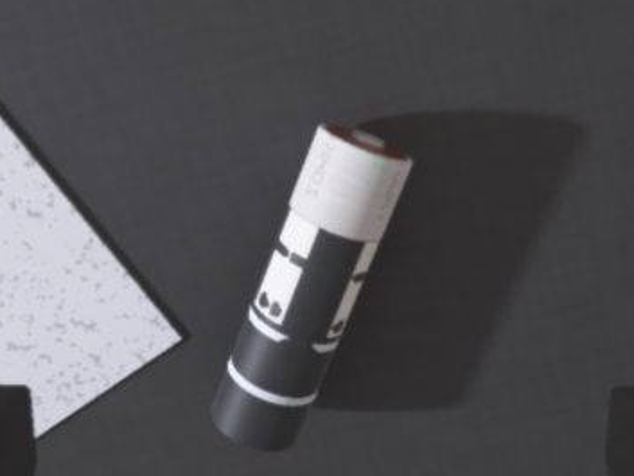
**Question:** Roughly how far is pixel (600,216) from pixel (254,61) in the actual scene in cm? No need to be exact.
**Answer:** 9 cm

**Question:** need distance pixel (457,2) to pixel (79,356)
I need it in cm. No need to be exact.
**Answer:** 12 cm

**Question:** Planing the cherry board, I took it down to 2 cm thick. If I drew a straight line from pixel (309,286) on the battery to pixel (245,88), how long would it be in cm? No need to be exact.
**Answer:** 5 cm

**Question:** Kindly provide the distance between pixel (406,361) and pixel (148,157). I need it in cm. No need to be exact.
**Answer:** 8 cm

